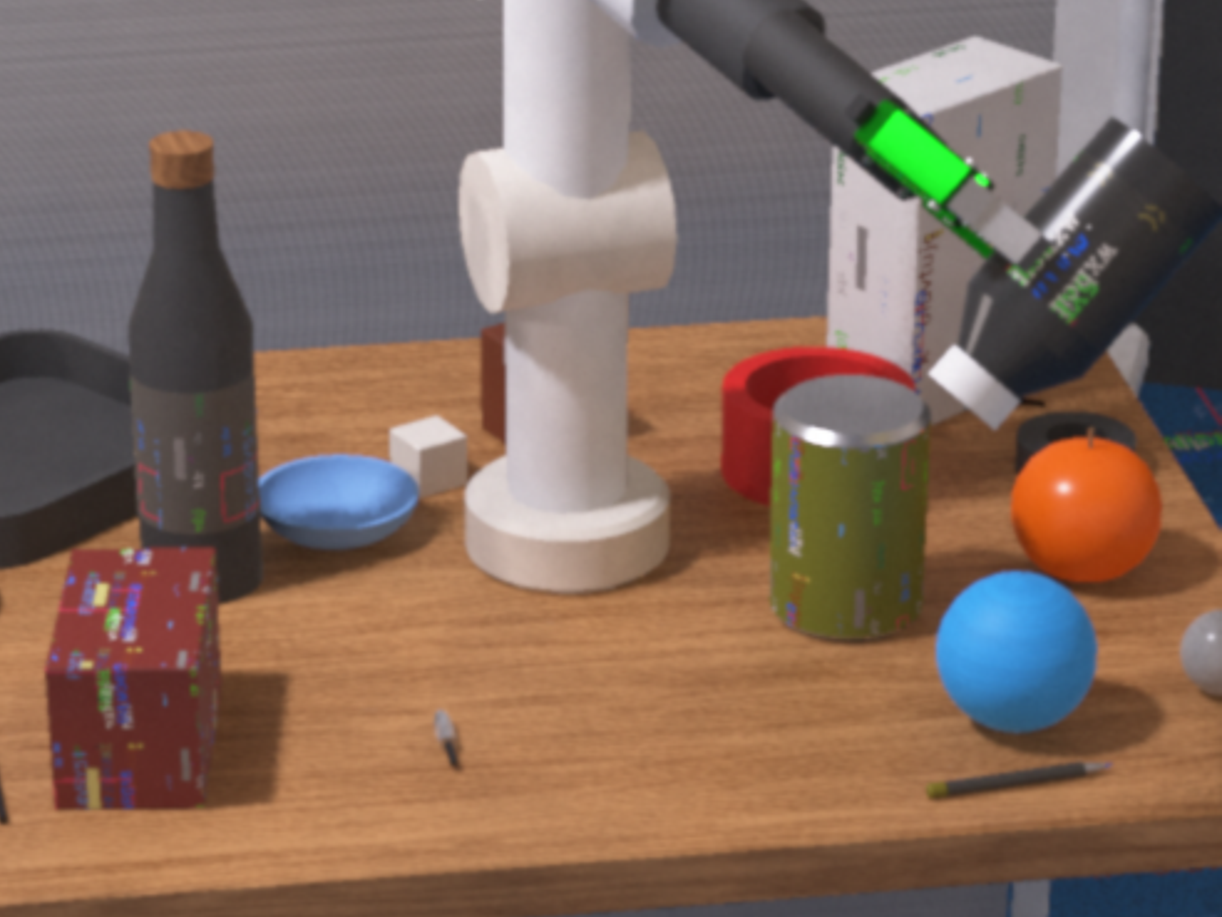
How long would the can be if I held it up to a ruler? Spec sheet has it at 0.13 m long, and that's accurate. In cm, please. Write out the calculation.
Real size = 13.0 cm (given)
There's nothing to calculate: the length is 13.0 cm.
